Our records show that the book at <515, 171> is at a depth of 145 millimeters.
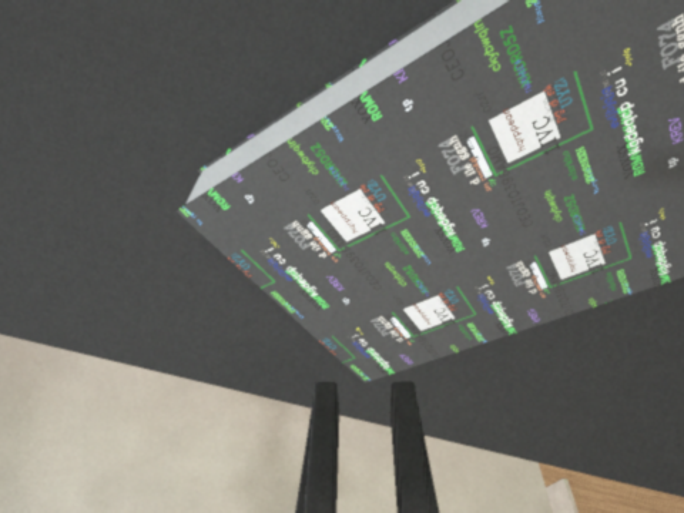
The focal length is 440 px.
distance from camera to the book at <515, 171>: 145 millimeters
